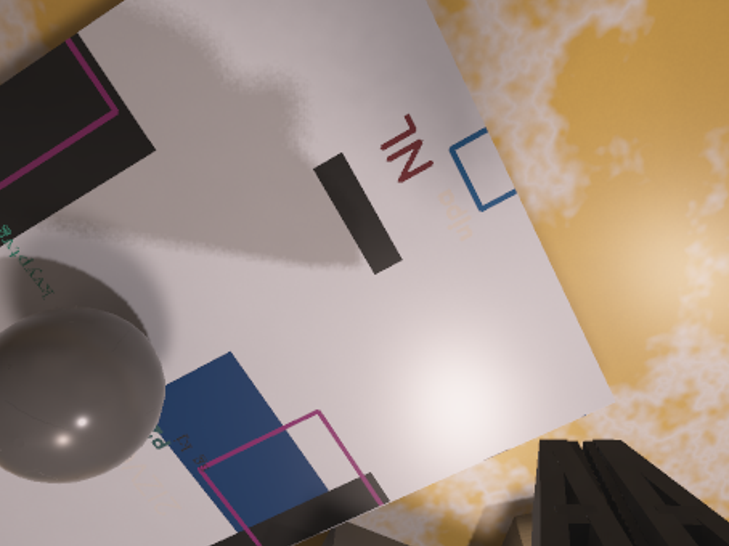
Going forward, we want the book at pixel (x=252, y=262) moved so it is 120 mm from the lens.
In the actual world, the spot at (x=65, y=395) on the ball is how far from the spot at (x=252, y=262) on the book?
roughly 54 mm
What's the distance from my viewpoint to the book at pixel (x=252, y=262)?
That's 152 mm.
